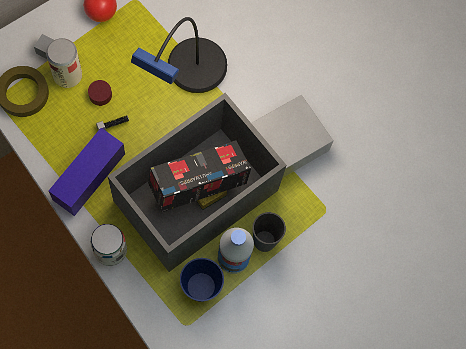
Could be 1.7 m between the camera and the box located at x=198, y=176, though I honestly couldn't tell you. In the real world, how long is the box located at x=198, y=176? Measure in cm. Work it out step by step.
Depth: about 188.4 cm
Endpoints: (152, 191), (246, 159)
Size in pixels = sqrt((246 - 152)^2 + (191 - 159)^2) = 99 px
Focal length: about 920 px
Actual size = depth * size in pixels / focal length = 188.4 * 99 / 920 = 20.3 cm
